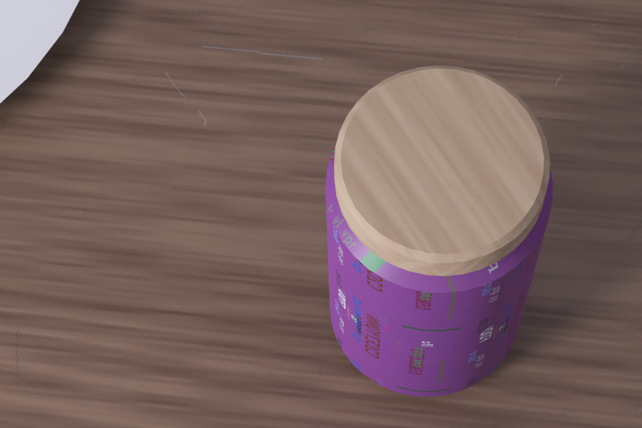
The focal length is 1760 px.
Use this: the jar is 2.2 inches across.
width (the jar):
2.2 inches
